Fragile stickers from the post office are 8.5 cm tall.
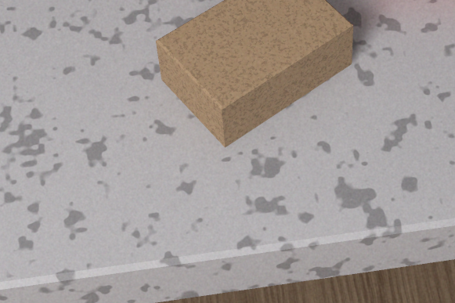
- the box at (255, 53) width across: 4.8 cm
